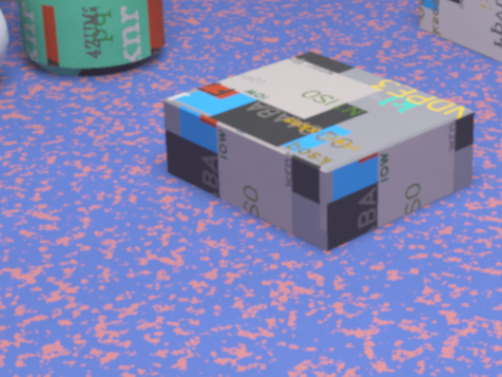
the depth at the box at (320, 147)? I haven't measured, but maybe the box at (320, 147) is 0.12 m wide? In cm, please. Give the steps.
Physical span: about 10.1 cm
Edges: (170, 97), (444, 196)
Apparent span = sqrt((444 - 170)^2 + (196 - 97)^2) = 291 px
Focal length: about 1350 px
Distance = focal length * physical span / apparent span = 1350 * 10.1 / 291 = 46.9 cm
